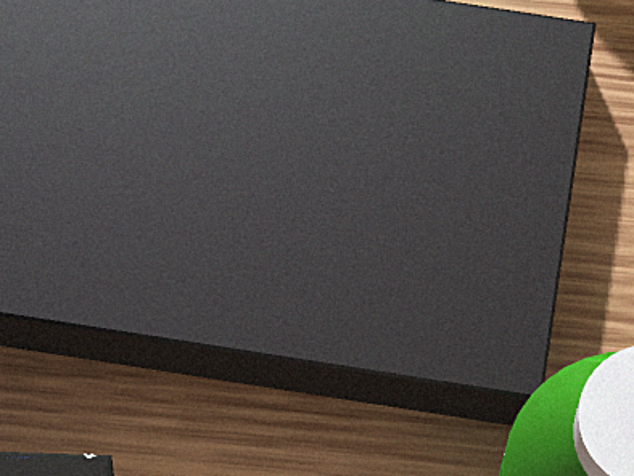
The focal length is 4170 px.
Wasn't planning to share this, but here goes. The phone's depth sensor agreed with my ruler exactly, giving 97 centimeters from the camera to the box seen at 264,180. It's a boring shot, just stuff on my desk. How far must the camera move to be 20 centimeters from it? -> 77 centimeters.
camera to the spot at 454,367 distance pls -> About 95.7 centimeters.
